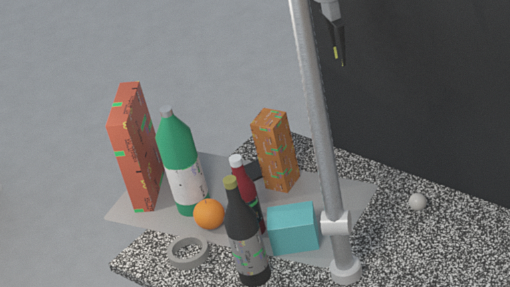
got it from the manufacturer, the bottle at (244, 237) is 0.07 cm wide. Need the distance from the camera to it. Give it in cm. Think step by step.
0.07 cm can't be right, so I'll go by the picture.
Physical size ~ 7.2 cm
Edges: (227, 235), (258, 226)
Apparent size = sqrt((258 - 227)**2 + (235 - 226)**2) = 32 px
Focal length ~ 1230 px
Distance from the camera = focal length * physical size / apparent size = 1230 * 7.2 / 32 = 276.8 cm
